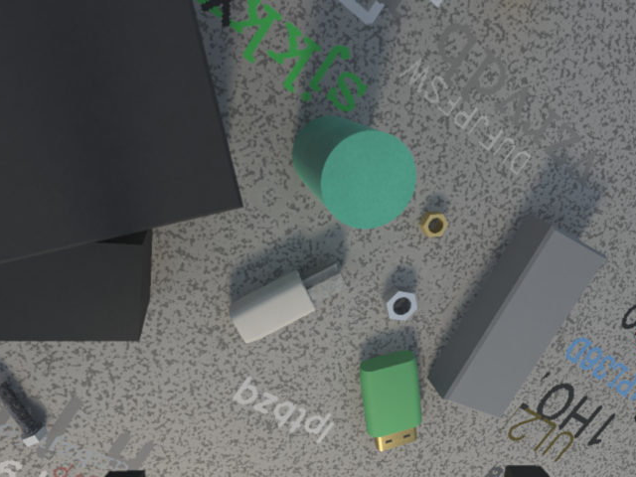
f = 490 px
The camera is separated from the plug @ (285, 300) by 0.185 m.
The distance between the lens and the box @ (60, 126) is 0.09 m.
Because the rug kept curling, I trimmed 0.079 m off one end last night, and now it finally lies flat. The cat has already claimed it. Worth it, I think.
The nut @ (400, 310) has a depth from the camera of 0.209 m.
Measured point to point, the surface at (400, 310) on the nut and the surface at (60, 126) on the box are 0.154 m apart.
